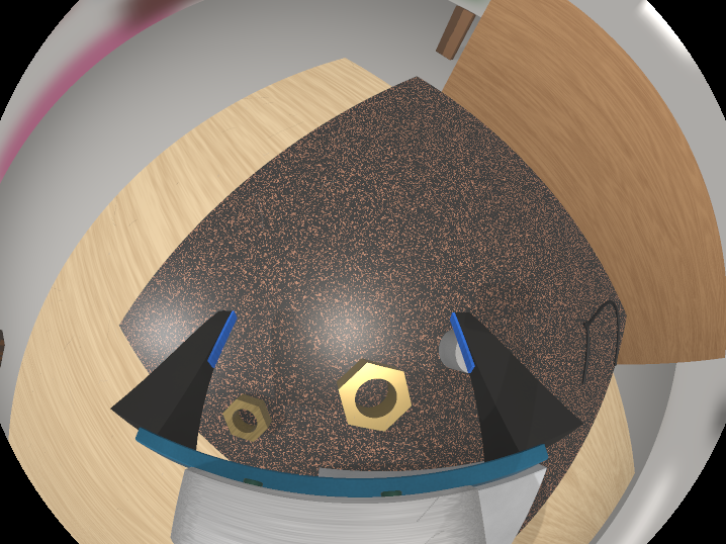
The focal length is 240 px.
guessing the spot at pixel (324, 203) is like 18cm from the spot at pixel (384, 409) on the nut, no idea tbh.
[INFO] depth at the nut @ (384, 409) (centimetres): 13.2
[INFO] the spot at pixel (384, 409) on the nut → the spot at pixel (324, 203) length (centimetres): 14.2
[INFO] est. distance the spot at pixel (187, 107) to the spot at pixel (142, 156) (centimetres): 35.1
